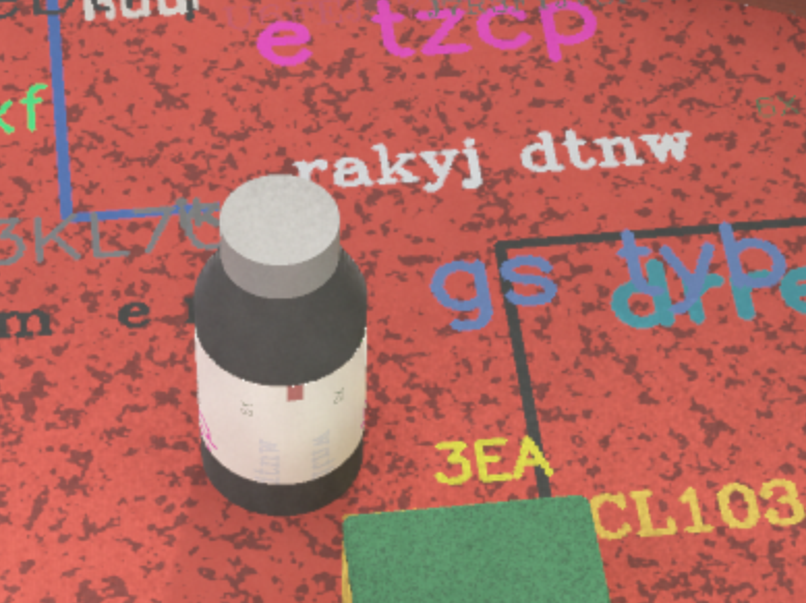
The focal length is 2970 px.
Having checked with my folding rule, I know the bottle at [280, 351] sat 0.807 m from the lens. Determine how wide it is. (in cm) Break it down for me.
Distance ≈ 80.7 cm (your figure)
Opposite edges: (195, 345), (365, 345)
Apparent span = 365 - 195 = 170 px
Actual span = distance * apparent span / focal length = 80.7 * 170 / 2970 = 4.6 cm
